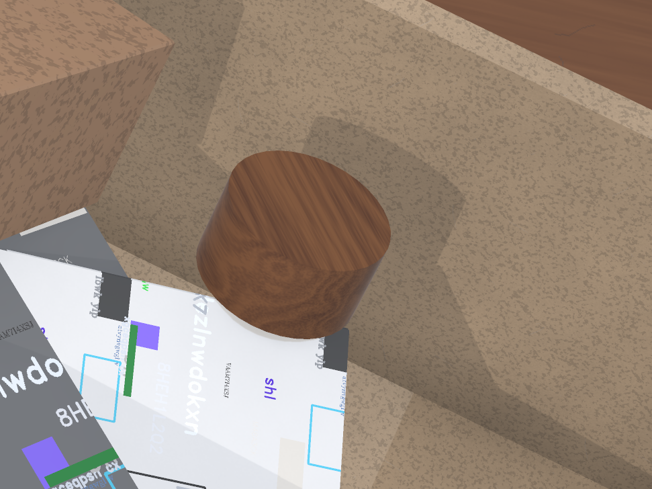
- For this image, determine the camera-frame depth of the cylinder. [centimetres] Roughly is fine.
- 84cm
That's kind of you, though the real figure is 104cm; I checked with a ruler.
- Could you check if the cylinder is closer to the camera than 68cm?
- no
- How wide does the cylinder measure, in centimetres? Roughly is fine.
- 6cm
